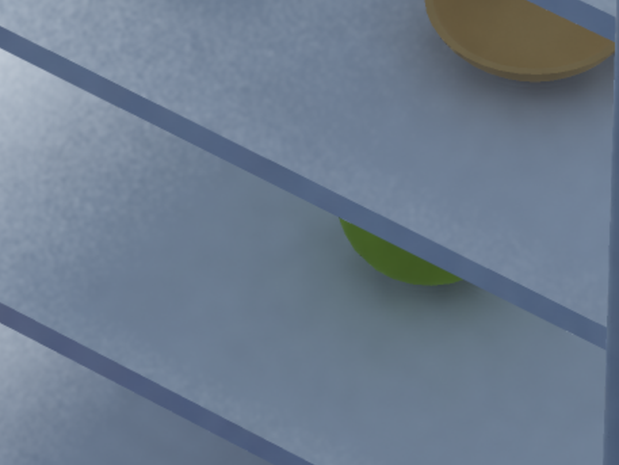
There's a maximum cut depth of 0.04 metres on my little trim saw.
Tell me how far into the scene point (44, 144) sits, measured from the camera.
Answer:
2.7 metres
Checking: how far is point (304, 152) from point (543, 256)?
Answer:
0.1 metres
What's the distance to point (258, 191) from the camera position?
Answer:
2.68 metres
